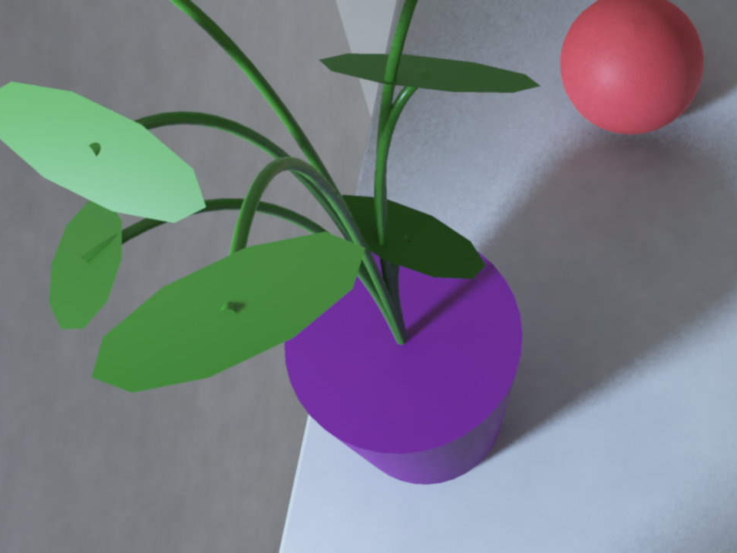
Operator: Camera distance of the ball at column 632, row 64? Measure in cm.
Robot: 84.1 centimetres
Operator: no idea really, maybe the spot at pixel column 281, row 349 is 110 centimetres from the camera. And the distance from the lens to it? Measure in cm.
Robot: 160.3 centimetres
